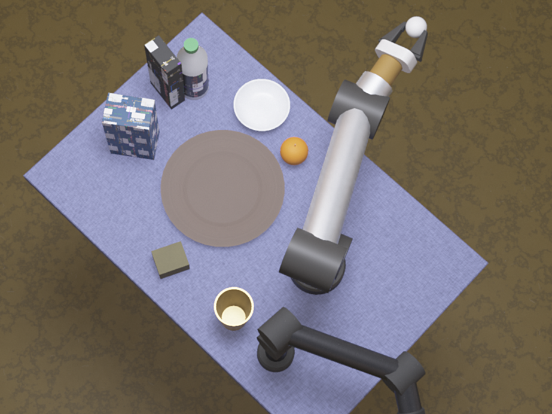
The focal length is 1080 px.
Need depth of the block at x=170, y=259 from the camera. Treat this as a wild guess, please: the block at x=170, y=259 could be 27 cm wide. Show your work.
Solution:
True size ≈ 6.6 cm
Edges: (155, 265), (185, 254)
Size in the image = √((185 - 155)² + (265 - 254)²) = 32 px
Depth = focal length · true size / size in the image = 1080 · 6.6 / 32 = 222.8 cm
